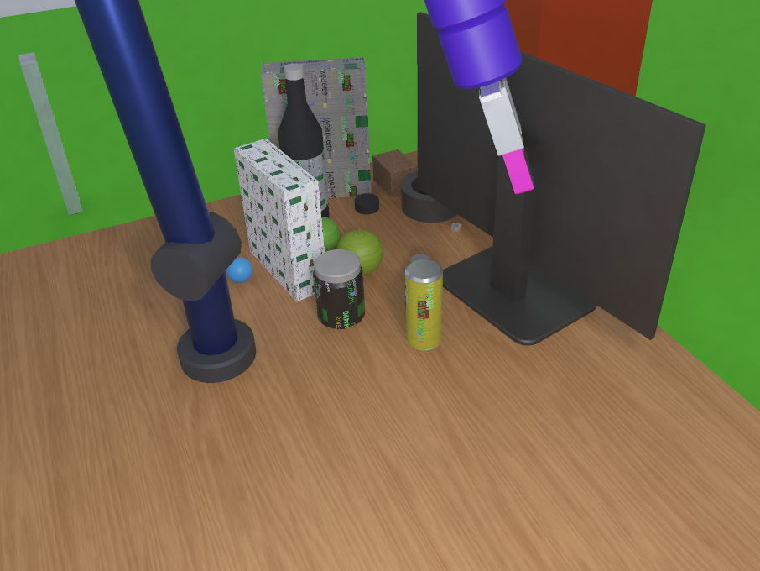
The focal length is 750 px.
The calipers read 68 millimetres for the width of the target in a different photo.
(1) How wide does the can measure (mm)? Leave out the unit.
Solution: 51
